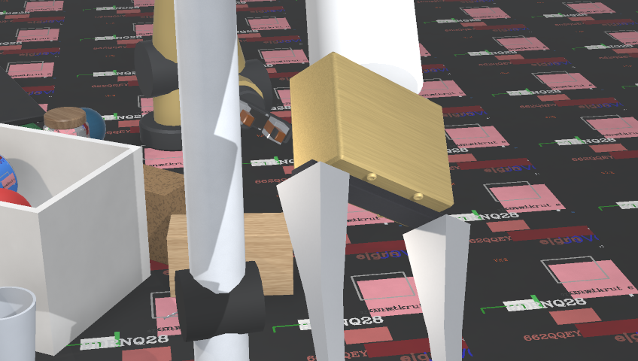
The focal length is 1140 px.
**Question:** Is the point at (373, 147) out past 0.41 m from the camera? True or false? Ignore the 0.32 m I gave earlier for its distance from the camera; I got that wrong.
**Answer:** True.

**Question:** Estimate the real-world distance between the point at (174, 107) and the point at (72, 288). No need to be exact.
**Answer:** Measured in 3D, the distance from the point at (174, 107) to the point at (72, 288) is 0.57 m.

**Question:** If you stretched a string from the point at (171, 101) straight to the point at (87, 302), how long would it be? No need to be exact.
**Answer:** A string stretched from the point at (171, 101) to the point at (87, 302) would measure 0.55 m.

